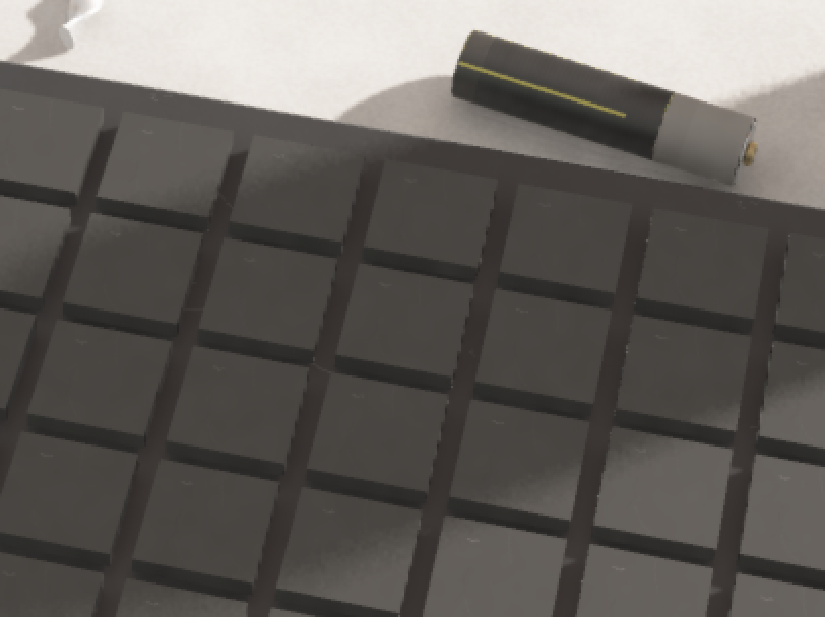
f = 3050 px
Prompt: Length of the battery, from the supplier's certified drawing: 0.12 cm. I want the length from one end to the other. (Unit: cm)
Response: That 0.12 cm doesn't fit this picture. I'd estimate 4.6 cm.

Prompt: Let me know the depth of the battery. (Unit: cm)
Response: Approximately 44.5 cm

